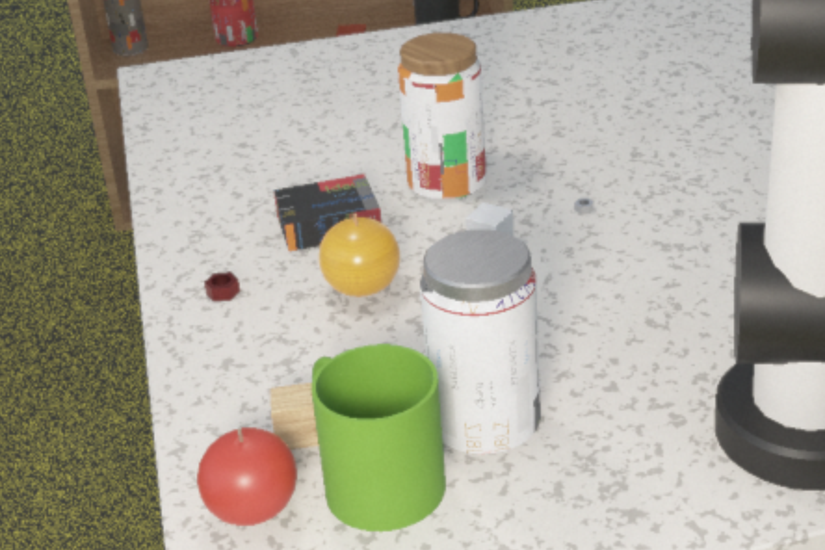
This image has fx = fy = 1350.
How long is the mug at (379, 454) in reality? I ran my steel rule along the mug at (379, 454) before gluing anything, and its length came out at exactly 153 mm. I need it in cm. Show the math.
Real size ≈ 15.3 cm (given)
There's nothing to calculate: the length is 15.3 cm.
